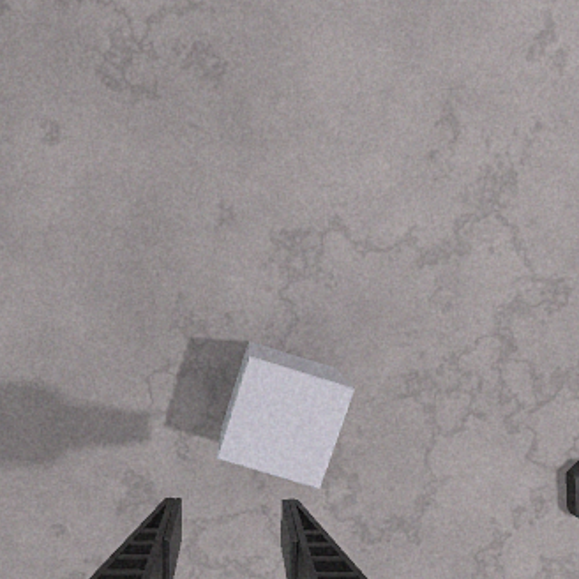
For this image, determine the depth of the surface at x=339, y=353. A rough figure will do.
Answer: About 25 cm from the camera.
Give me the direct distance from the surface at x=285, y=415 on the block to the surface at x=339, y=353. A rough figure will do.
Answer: It comes to 6 cm.
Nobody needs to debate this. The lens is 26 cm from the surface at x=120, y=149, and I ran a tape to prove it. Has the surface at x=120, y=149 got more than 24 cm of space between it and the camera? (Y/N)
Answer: Y.
